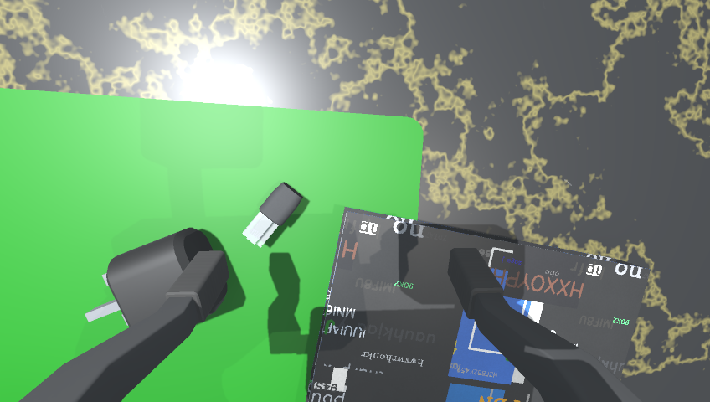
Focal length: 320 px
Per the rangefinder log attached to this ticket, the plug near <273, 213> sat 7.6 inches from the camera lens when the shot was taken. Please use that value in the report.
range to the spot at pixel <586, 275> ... 8.2 inches
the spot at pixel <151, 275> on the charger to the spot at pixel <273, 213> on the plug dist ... 2.7 inches
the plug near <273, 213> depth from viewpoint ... 7.6 inches
